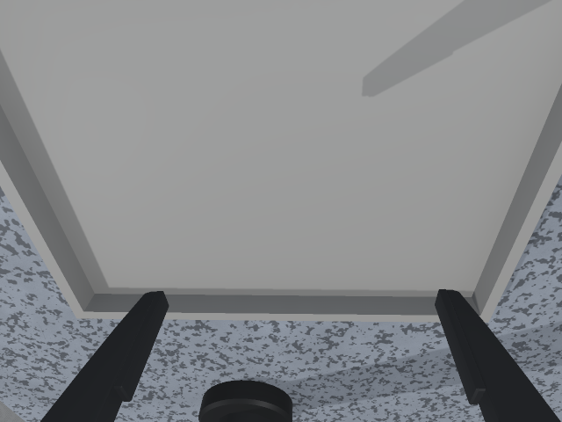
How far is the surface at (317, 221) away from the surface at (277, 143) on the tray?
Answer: 5.6cm
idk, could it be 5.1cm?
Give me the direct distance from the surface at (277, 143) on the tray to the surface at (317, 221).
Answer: 5.6cm
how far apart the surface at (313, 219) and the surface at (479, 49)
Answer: 11.9cm
